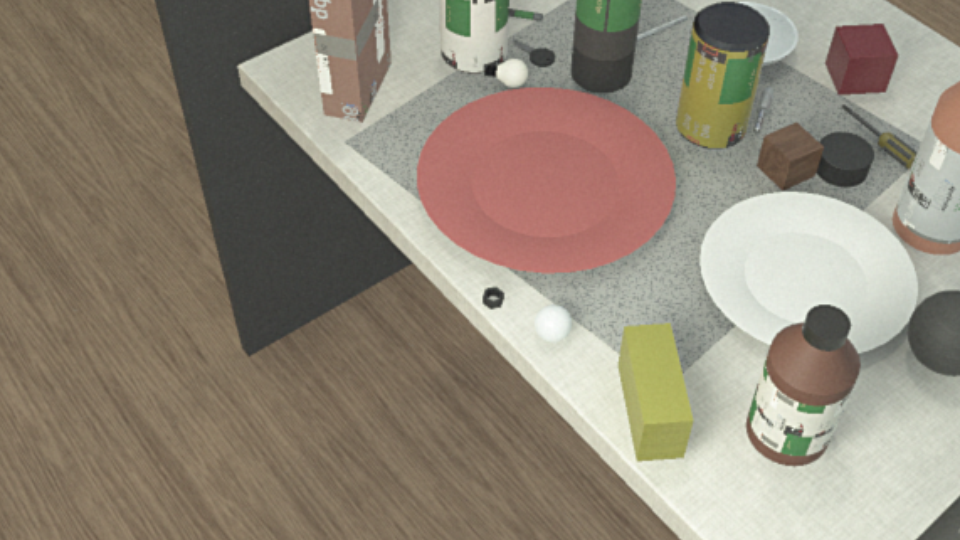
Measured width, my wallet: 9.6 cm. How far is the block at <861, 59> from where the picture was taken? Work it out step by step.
True span ≈ 6.6 cm
Edge pixels: (826, 61), (896, 57)
Span in pixels = √((896 − 826)² + (61 − 57)²) = 70 px
Focal length ≈ 1190 px
Depth = focal length × true span ÷ span in pixels = 1190 × 6.6 ÷ 70 = 112.2 cm
